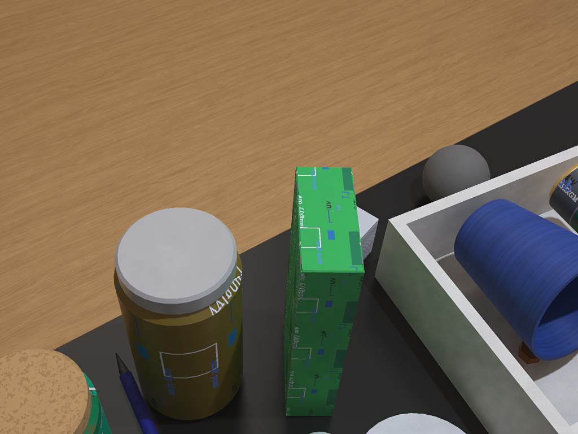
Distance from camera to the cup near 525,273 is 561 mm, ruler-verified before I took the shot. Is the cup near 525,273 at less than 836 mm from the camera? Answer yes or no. yes
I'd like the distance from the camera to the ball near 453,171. roughly 713 mm
